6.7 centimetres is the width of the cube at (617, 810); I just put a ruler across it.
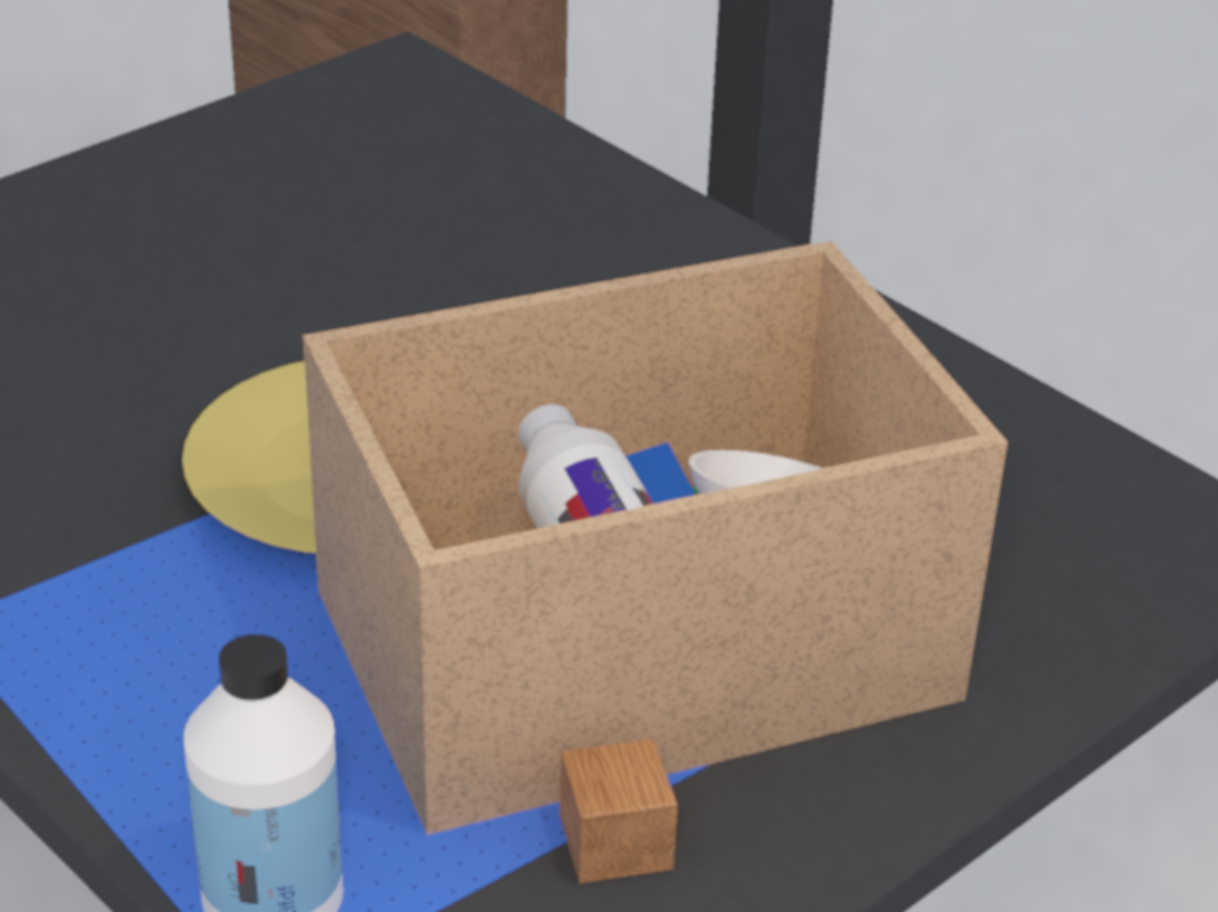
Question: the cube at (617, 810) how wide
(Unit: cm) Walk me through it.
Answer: Real span = 6.7 cm, as given
So the width is 6.7 cm.
